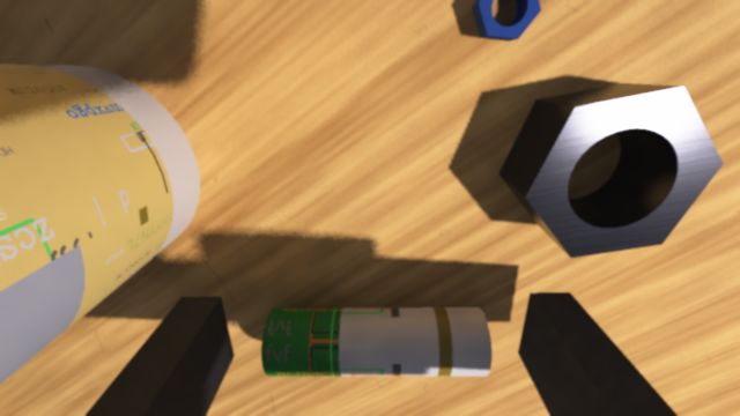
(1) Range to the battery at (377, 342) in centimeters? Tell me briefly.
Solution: 10 centimeters from the camera.
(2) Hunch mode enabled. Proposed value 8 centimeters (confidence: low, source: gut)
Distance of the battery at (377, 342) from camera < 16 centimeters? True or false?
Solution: true
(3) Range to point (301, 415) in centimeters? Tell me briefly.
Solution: Maybe 14 centimeters.
